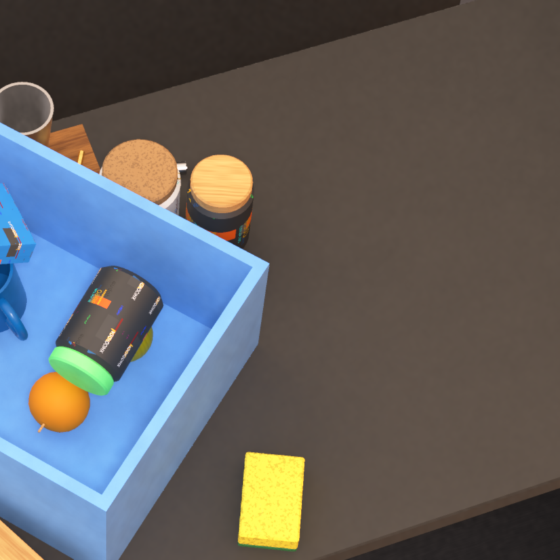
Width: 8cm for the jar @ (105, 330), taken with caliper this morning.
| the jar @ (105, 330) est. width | 8cm |
